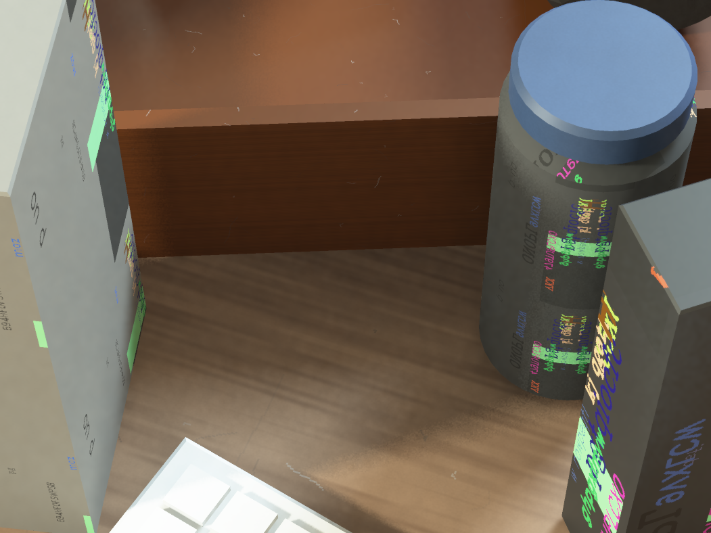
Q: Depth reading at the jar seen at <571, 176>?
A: About 56.1 cm from the camera.
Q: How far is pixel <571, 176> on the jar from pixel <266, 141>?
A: They're about 13.1 cm apart.
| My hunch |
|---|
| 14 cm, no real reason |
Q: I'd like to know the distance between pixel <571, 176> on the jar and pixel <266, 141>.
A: Roughly 13.1 cm in a straight line.
